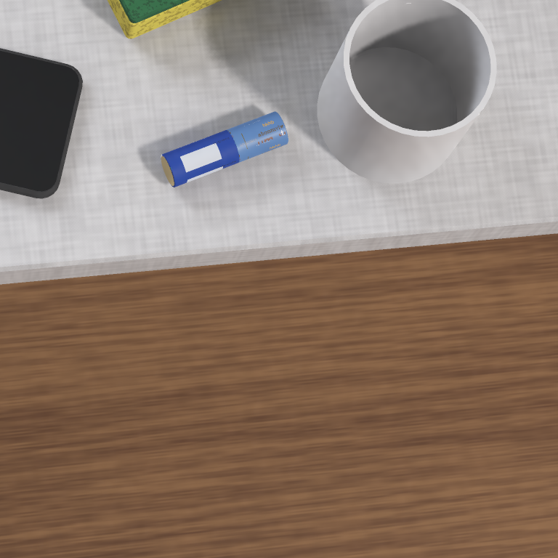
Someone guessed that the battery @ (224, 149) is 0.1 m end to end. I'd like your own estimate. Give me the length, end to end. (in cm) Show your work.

Distance ≈ 121.7 cm
Edge pixels: (164, 172), (284, 126)
Size in the image = √((284 − 164)² + (172 − 126)²) = 129 px
Focal length ≈ 2360 px
Real size = distance × size in the image / focal length = 121.7 × 129 / 2360 = 6.7 cm
